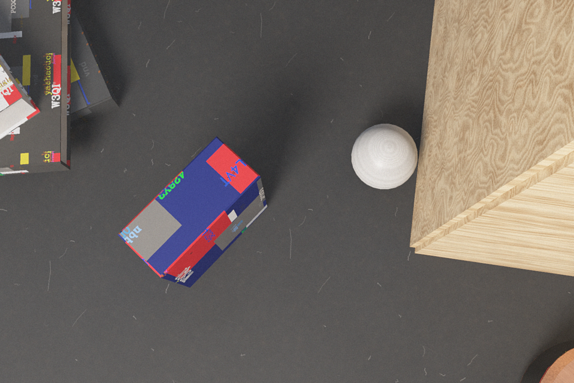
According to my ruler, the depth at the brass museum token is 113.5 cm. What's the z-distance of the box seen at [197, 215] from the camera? 28.7 cm
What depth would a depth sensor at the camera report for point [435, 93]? 35.2 cm
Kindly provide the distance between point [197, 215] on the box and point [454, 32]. 17.1 cm
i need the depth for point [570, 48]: 16.3 cm
